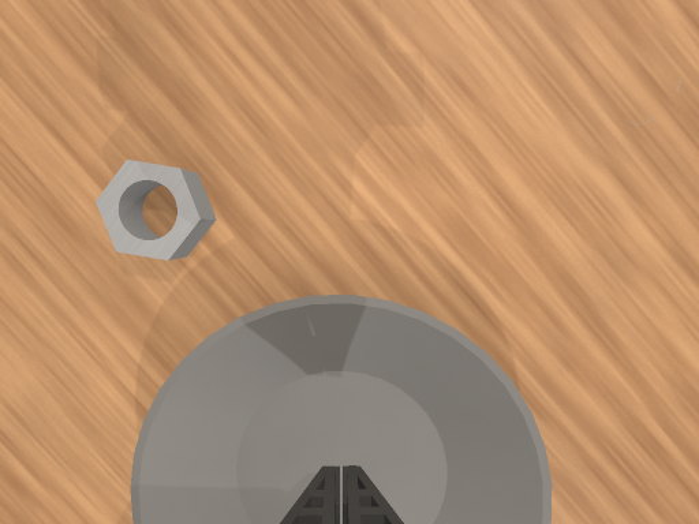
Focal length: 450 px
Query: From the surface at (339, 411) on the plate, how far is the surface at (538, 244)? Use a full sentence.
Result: A string stretched from the surface at (339, 411) on the plate to the surface at (538, 244) would measure 9.8 cm.
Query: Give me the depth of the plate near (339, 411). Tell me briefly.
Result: The depth of the plate near (339, 411) is 17.2 cm.
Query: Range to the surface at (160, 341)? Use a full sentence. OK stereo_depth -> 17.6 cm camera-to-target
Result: The distance between the lens and the surface at (160, 341) is 17.6 cm.
